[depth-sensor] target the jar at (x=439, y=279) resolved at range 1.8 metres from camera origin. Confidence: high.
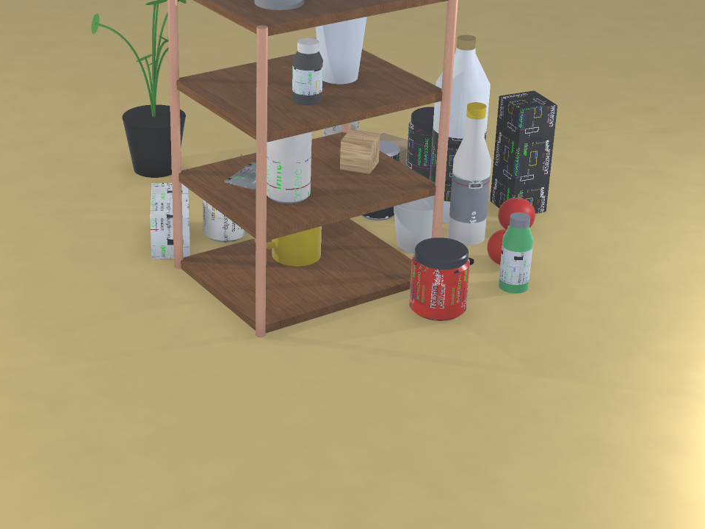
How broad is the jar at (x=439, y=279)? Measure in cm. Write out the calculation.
Distance = 180.0 cm (from the question)
Opposite edges: (411, 276), (467, 281)
Span in the image = √((467 - 411)² + (281 - 276)²) = 56 px
Focal length ≈ 1450 px
Physical span = distance · span in the image / focal length = 180.0 · 56 / 1450 = 7.0 cm
